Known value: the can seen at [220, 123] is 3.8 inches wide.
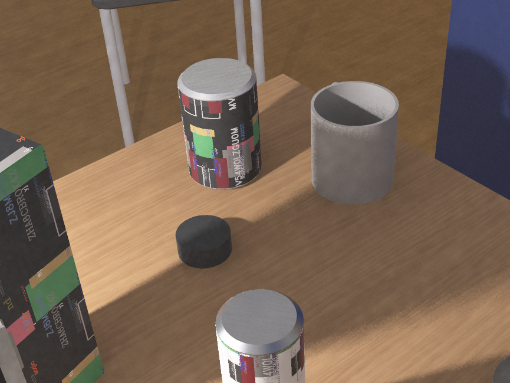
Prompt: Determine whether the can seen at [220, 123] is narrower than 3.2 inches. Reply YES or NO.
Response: NO

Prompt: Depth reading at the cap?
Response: roughly 38 inches

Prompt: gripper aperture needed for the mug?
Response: roughly 4.1 inches

